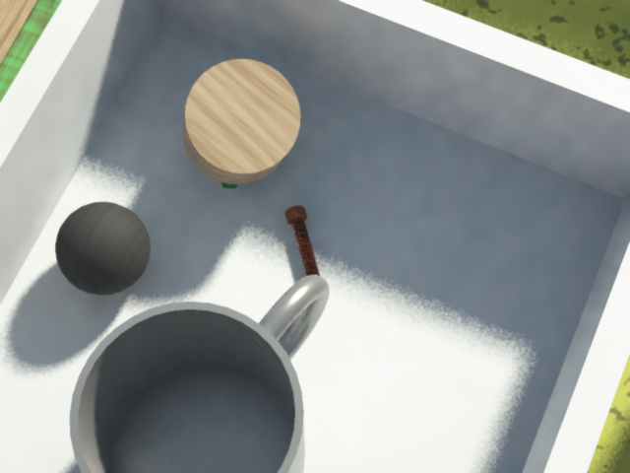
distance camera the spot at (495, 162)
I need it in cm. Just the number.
53.1
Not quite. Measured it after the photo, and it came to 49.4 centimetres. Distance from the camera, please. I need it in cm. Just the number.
49.4
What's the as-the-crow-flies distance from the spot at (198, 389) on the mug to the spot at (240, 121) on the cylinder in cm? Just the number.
10.6
